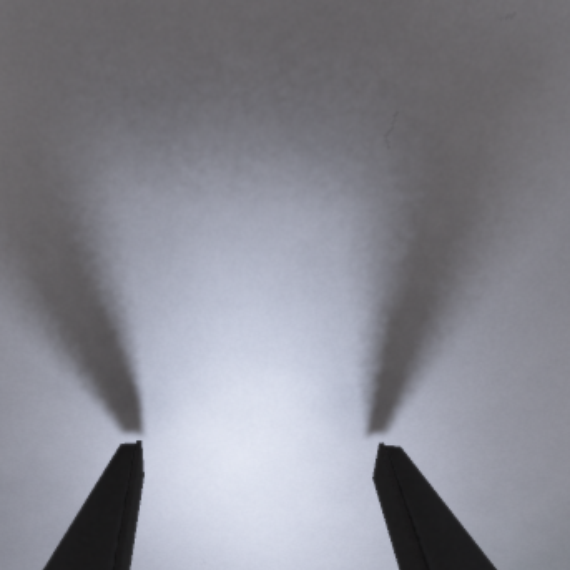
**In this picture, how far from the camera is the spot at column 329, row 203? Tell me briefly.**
It's roughly 12.3 centimetres from the lens.

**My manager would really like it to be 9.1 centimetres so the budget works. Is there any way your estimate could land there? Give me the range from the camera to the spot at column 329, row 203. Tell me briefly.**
Looks like 12.3 centimetres.

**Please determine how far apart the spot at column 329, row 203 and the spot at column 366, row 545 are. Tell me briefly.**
That's roughly 9.9 centimetres.

